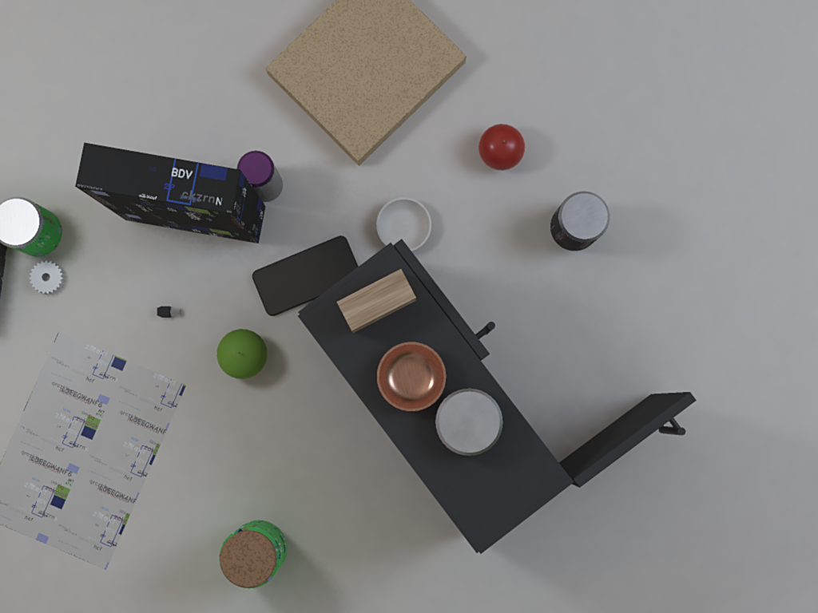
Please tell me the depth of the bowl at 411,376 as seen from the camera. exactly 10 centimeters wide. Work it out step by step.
Physical size = 10.0 cm (as stated)
Endpoints: (377, 376), (445, 376)
Apparent size = 445 - 377 = 68 px
Focal length ≈ 1230 px
Distance = focal length × physical size / apparent size = 1230 × 10.0 / 68 = 180.9 cm
